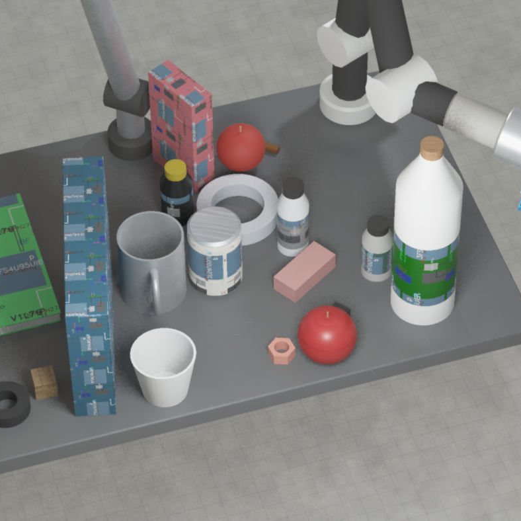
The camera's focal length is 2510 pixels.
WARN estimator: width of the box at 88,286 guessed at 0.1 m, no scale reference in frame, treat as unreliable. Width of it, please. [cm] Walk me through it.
Depth ≈ 319.7 cm
Edges: (65, 287), (112, 285)
Span in the image = √((112 − 65)² + (287 − 285)²) = 47 px
True span = depth × span in the image / focal length = 319.7 × 47 / 2510 = 6.0 cm
